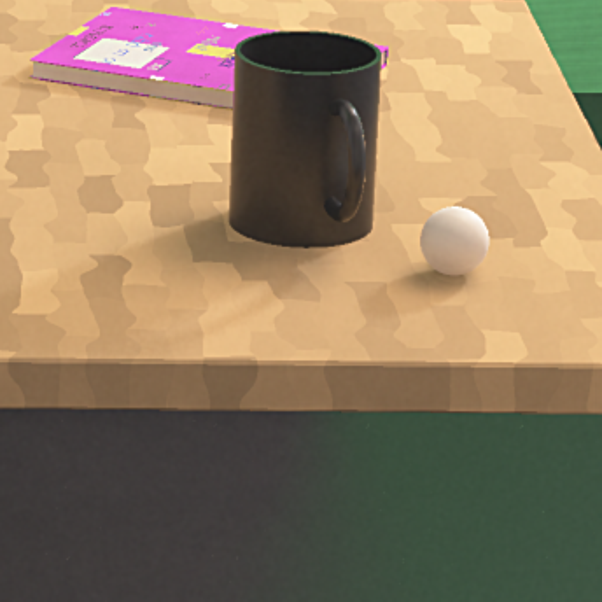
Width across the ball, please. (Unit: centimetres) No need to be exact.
4 cm.
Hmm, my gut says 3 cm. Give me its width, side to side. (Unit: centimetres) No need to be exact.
4 cm.
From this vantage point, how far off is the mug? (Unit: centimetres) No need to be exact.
200 cm.
